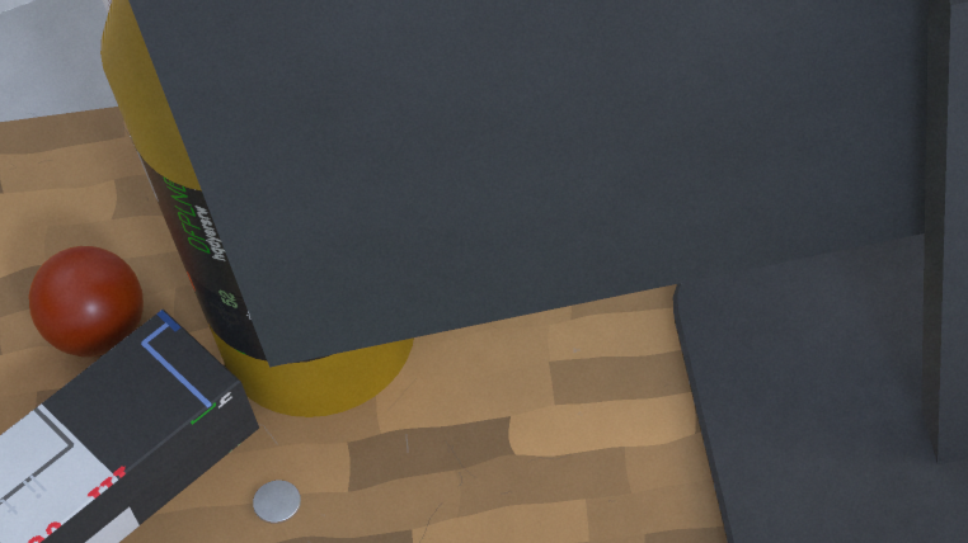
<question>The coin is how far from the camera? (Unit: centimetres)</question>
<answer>102 cm</answer>
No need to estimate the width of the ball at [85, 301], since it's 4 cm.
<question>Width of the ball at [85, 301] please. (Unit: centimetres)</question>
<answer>4 cm</answer>
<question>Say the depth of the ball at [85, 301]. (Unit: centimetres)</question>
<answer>99 cm</answer>
